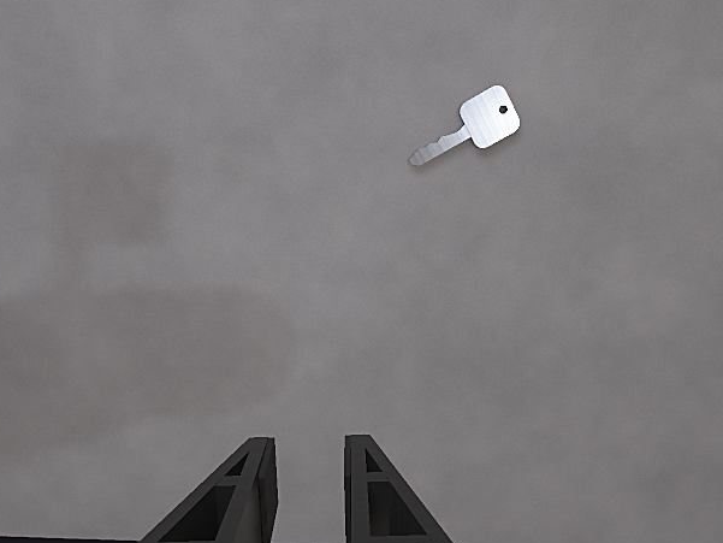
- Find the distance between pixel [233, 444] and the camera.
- 10.9 in
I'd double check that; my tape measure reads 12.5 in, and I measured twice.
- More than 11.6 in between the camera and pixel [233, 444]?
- Yes
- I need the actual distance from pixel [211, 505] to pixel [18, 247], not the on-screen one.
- 9.6 in
